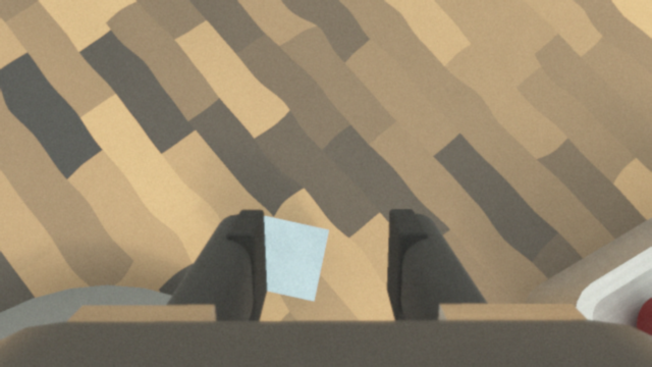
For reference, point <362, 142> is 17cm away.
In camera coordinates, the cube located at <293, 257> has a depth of 13.7cm.
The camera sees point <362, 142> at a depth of 17cm.
